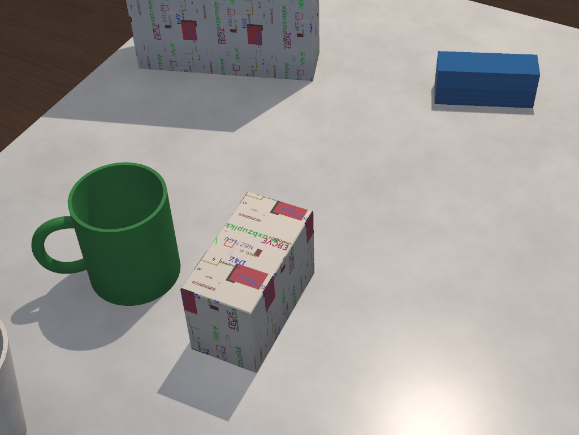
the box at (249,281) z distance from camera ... 65 centimetres
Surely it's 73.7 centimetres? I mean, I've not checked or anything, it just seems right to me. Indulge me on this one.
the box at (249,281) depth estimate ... 65 centimetres
